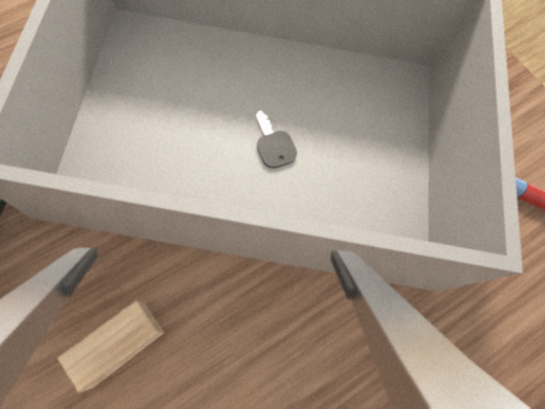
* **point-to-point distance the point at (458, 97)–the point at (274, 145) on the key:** 13.5 cm
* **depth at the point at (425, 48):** 32.9 cm
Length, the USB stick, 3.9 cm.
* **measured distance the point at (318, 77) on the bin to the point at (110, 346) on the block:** 25.6 cm
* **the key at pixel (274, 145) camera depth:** 29.7 cm
